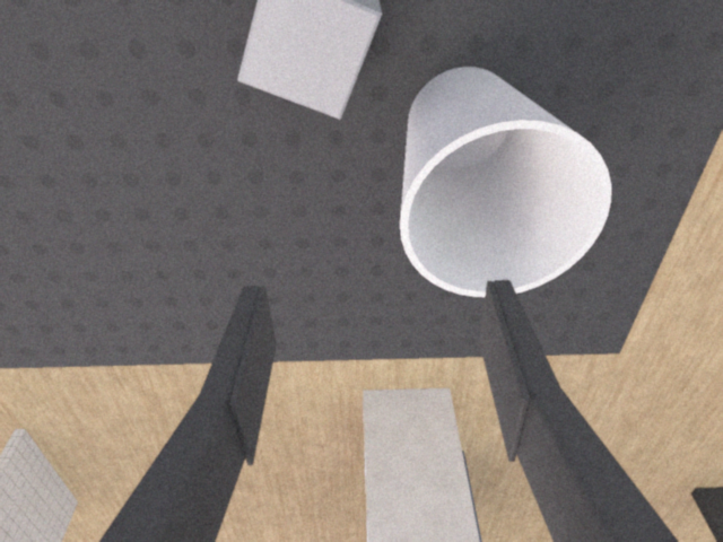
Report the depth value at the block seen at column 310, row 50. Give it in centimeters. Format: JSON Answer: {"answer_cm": 21.5}
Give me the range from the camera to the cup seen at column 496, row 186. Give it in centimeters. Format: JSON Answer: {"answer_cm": 27.8}
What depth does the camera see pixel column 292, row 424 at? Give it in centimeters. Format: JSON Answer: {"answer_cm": 201.2}
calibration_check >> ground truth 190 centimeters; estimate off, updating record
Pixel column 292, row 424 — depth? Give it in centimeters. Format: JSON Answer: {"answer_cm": 190}
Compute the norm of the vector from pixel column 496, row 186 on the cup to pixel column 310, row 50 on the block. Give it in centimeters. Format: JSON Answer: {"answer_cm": 11.6}
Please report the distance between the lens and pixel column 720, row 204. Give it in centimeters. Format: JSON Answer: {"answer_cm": 133.8}
